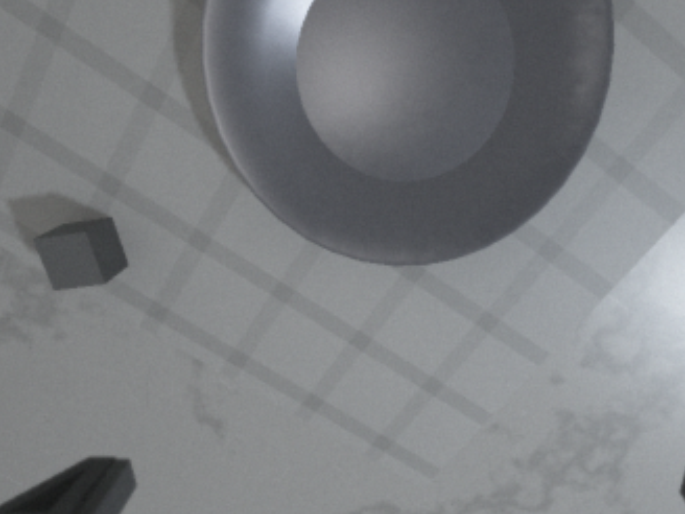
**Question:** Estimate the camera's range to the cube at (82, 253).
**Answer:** Roughly 0.274 m.

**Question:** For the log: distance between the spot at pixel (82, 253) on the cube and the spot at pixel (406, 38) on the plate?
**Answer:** Roughly 0.176 m.

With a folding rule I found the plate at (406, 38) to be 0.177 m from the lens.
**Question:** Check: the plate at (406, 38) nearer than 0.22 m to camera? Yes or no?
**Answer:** Yes.

